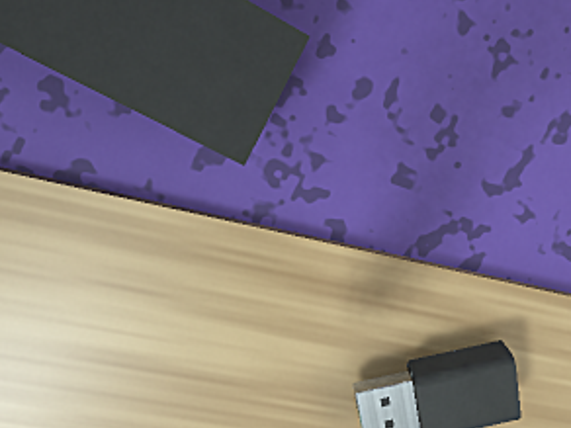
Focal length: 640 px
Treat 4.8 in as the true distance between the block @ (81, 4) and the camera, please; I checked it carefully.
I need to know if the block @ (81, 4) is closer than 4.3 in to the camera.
nope
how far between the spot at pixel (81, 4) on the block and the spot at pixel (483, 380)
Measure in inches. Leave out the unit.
5
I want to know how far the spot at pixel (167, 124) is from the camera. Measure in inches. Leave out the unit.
5
